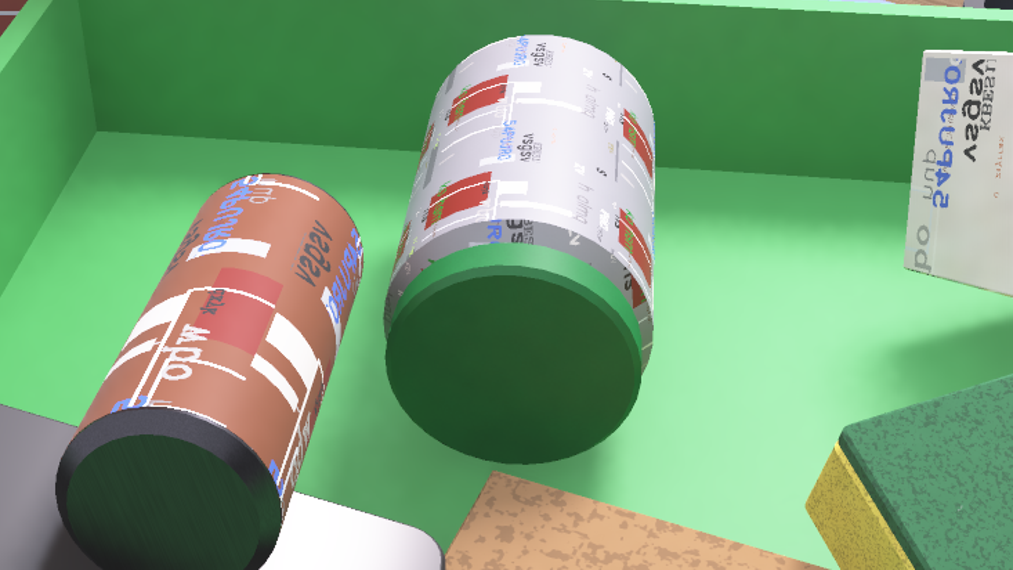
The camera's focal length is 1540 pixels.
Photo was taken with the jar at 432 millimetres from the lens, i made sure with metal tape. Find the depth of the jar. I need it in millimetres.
432 millimetres, as you mentioned.
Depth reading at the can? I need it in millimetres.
The camera is 354 millimetres from the can.
